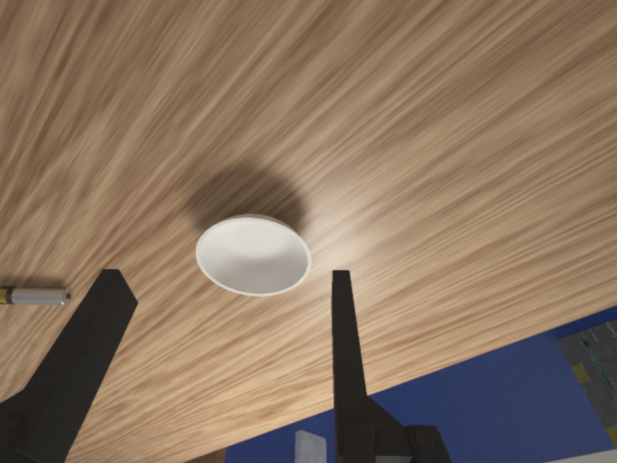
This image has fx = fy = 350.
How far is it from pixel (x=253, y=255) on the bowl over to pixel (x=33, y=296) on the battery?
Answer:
about 223 millimeters
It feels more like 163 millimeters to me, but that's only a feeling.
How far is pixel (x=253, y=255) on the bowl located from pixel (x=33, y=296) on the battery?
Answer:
about 223 millimeters
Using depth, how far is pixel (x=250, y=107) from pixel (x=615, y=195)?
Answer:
about 287 millimeters
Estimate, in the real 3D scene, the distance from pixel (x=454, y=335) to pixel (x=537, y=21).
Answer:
about 331 millimeters
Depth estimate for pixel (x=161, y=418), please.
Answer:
about 607 millimeters
